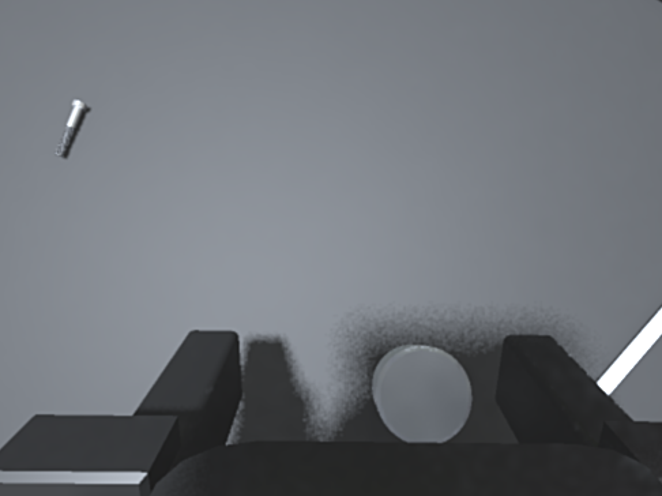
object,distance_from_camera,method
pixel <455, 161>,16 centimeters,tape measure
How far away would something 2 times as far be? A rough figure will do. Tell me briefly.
It works out to 32 centimeters.
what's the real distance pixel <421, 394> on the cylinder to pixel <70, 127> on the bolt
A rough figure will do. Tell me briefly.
It comes to 16 centimeters.
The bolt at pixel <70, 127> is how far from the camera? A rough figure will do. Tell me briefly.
Depth: 16 centimeters.
